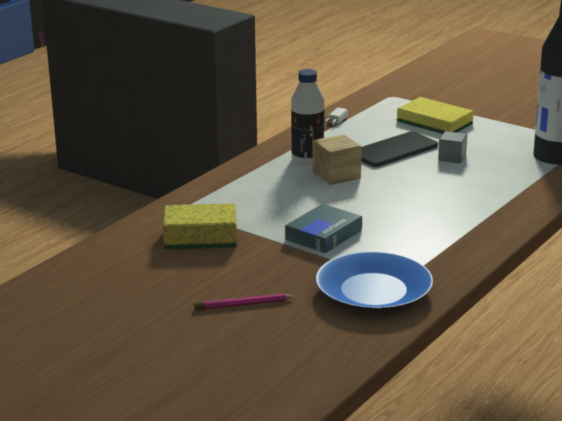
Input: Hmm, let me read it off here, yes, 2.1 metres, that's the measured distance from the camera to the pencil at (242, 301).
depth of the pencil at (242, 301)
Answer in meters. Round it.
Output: 2.1 metres
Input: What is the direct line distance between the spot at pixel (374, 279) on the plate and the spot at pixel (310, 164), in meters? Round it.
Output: 0.5 metres
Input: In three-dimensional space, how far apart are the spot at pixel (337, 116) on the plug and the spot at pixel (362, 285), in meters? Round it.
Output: 0.7 metres
